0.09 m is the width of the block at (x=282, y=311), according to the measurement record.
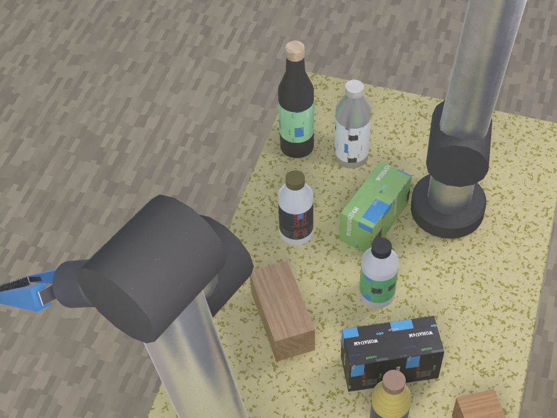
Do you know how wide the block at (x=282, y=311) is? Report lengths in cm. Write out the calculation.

True size ≈ 9.0 cm (from the question)
Answer: 9.0 cm
